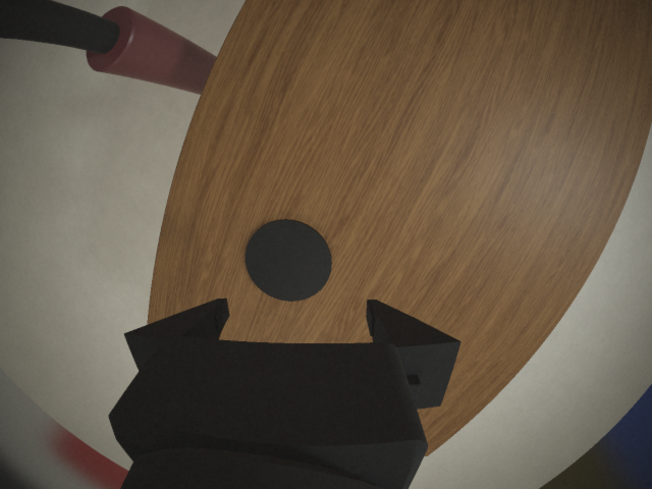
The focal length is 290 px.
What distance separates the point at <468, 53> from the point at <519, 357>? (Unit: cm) Approximately 43 cm
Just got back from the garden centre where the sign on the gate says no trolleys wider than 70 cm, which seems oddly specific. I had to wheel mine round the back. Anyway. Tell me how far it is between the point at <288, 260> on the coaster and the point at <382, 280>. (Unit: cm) Approximately 10.9 cm
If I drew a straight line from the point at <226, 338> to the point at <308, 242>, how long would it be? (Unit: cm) Approximately 18.7 cm
